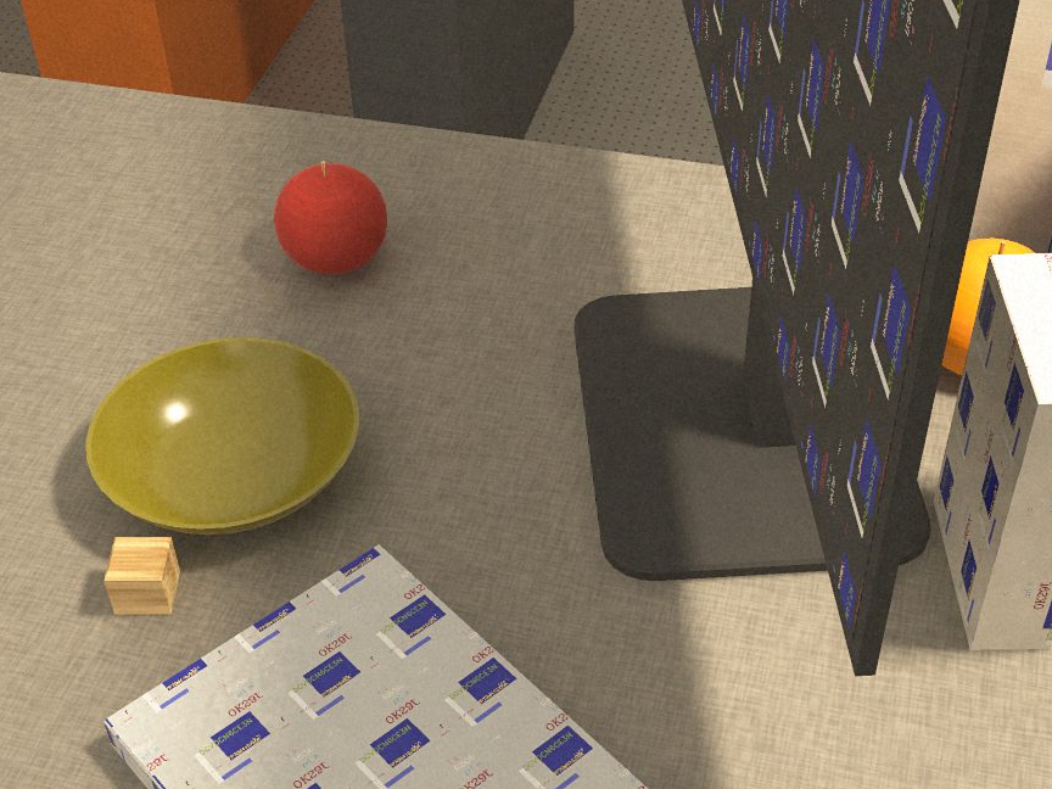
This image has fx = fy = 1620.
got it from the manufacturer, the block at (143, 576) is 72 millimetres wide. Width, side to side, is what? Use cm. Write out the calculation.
Actual size = 7.2 cm (from the question)
Answer: 7.2 cm
